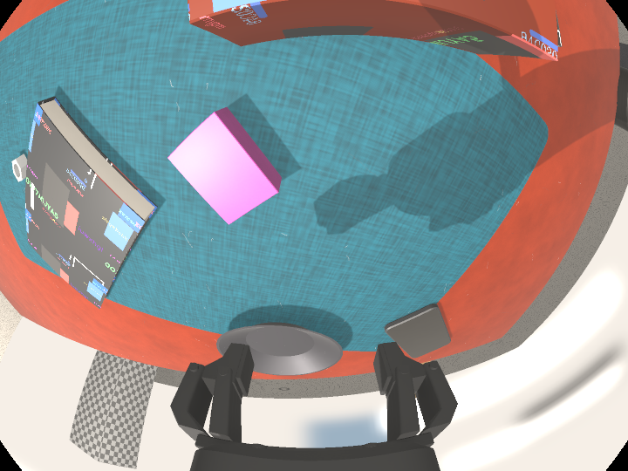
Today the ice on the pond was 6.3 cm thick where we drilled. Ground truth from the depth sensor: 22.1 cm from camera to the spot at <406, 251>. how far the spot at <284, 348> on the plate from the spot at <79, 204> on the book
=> About 33 cm.
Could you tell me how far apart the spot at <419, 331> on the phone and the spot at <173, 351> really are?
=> About 46.1 cm.
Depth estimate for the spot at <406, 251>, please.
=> 22.1 cm.
